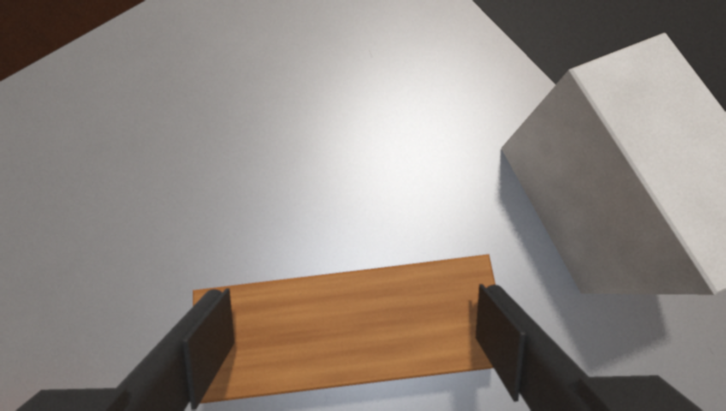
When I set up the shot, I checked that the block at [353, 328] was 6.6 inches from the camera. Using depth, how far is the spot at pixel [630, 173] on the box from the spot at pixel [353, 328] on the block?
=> As the crow flies, the spot at pixel [630, 173] on the box to the spot at pixel [353, 328] on the block is 5.4 inches.
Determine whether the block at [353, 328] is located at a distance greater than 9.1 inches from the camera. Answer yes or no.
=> No
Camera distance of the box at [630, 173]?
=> Seen from the camera, the box at [630, 173] lies at a depth of 5.3 inches.
